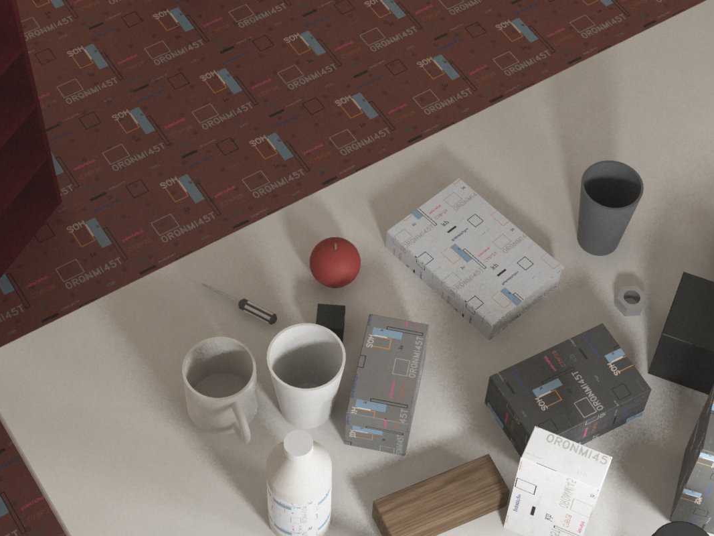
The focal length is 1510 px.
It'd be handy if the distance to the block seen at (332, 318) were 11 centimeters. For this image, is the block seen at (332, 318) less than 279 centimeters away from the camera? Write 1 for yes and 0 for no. 1
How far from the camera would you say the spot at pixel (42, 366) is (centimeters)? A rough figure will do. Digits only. 177
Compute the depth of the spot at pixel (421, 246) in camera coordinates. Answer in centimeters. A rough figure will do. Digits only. 184
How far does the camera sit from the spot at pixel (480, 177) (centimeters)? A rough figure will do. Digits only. 194
